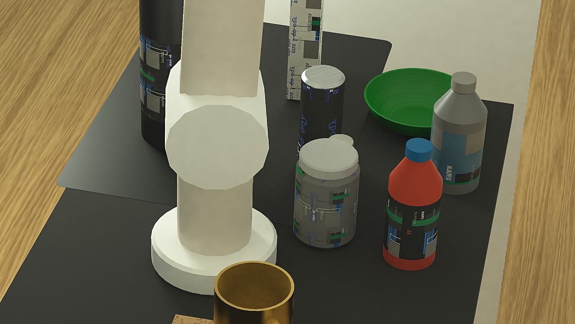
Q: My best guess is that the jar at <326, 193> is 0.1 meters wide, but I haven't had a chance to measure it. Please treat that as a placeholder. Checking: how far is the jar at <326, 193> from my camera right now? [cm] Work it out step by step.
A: Physical span ≈ 7.3 cm
Edge pixels: (294, 191), (357, 195)
Span in the image = √((357 − 294)² + (195 − 191)²) = 63 px
Focal length ≈ 1640 px
Distance from the camera = focal length × physical span / span in the image = 1640 × 7.3 / 63 = 190.0 cm
